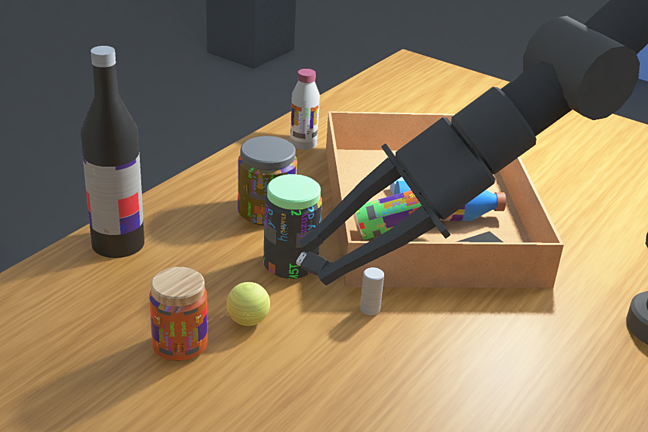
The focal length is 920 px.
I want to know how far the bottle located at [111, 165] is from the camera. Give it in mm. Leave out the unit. 1230
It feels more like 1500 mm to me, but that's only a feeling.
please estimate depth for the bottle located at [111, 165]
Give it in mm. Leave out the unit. 1230
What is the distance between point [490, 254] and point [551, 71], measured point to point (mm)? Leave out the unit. 491
